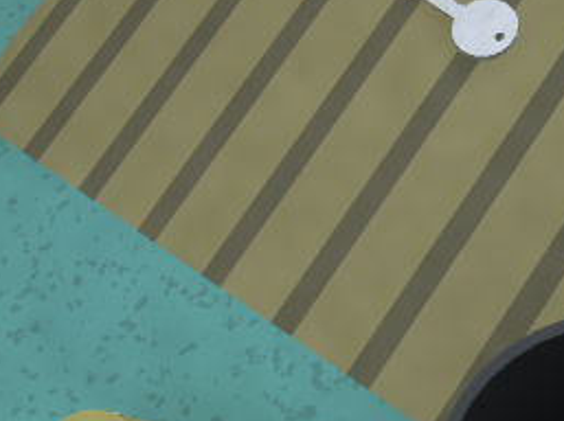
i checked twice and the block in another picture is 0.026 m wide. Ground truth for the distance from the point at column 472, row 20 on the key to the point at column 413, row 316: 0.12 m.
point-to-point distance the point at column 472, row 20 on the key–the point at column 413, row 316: 0.12 m
